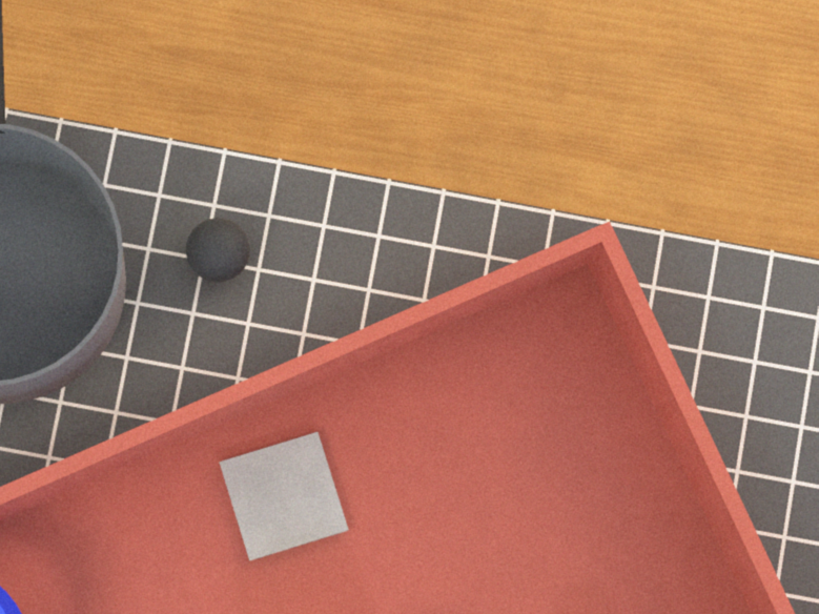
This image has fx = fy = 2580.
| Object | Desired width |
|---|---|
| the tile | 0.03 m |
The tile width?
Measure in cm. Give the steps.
Depth ≈ 169.8 cm
Endpoints: (235, 511), (332, 481)
Apparent span = √((332 − 235)² + (511 − 481)²) = 102 px
Actual span = depth × apparent span / focal length = 169.8 × 102 / 2580 = 6.7 cm
